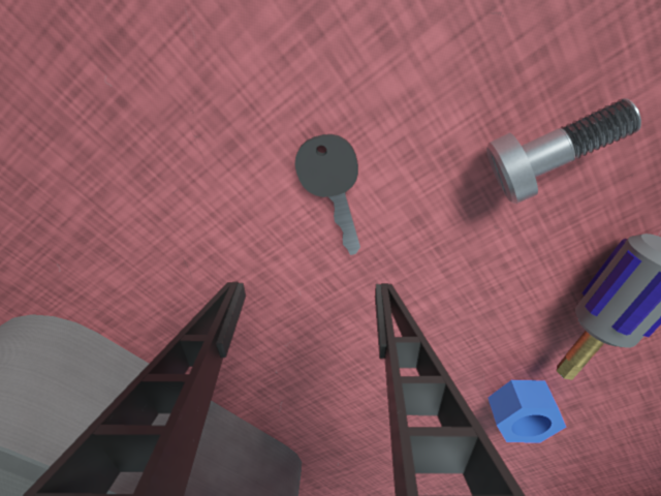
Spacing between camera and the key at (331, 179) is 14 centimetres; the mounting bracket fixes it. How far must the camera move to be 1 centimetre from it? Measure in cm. 13 centimetres
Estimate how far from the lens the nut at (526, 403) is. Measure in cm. ~19 centimetres
